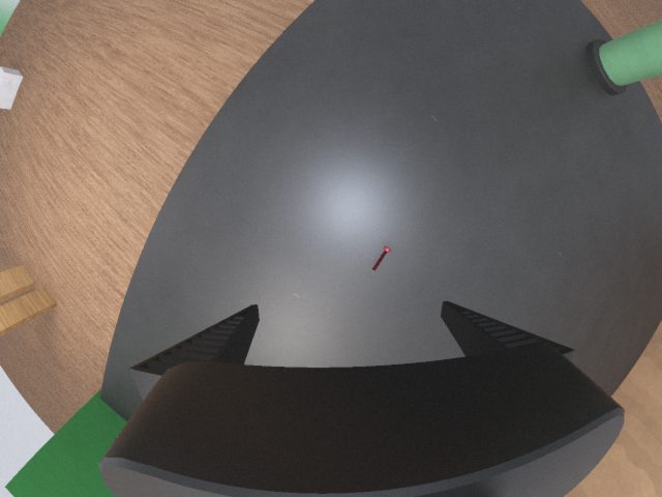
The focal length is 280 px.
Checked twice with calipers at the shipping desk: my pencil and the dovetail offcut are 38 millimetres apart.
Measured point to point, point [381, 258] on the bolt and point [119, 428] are 571 millimetres apart.
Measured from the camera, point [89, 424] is 299 millimetres away.
